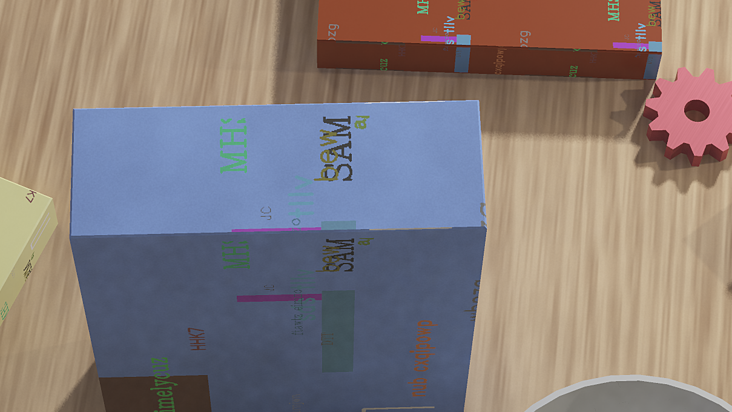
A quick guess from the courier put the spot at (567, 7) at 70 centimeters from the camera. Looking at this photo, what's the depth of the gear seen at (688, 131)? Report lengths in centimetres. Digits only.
122.1

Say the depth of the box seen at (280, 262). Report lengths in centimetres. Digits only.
98

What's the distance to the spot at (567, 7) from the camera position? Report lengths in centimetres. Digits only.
123.6

